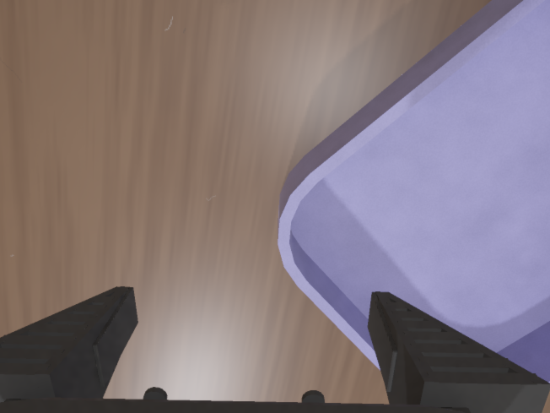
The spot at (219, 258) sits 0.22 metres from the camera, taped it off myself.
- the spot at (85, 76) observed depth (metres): 0.19
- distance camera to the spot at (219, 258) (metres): 0.22
